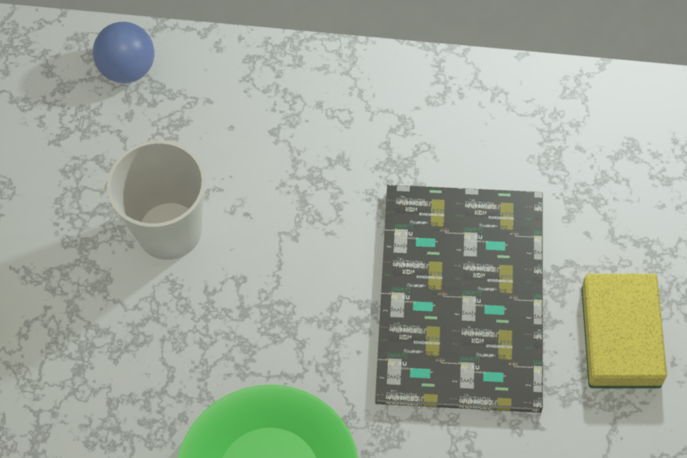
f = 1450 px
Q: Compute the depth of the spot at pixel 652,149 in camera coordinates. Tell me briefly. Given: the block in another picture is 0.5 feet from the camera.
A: I'd say 4.3 feet.
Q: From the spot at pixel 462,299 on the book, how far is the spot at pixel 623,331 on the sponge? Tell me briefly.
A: Somewhere around 0.5 feet.
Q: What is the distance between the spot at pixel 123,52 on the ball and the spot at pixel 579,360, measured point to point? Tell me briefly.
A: It comes to 1.6 feet.
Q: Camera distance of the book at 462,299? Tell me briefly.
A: Close to 4.1 feet.
